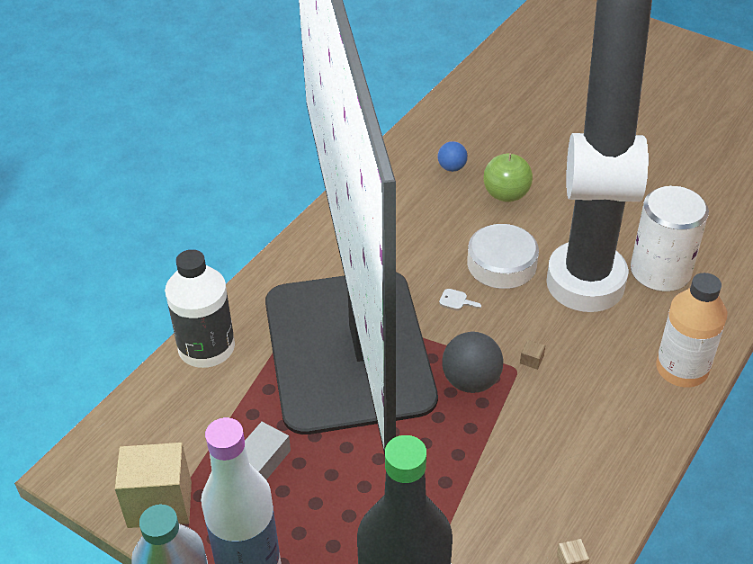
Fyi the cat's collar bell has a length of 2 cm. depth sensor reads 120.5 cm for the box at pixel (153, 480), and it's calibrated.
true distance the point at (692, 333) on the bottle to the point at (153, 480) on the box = 65.3 cm
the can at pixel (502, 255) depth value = 151.4 cm
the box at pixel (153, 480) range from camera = 120.5 cm
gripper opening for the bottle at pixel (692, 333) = 6.5 cm
